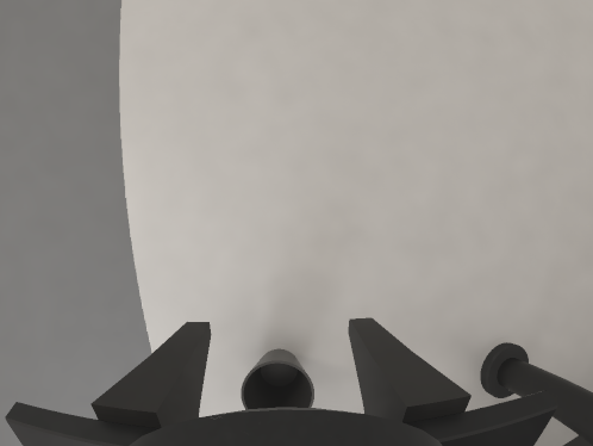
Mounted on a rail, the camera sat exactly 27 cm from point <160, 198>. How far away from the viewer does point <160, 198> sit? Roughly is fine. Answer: 27 cm
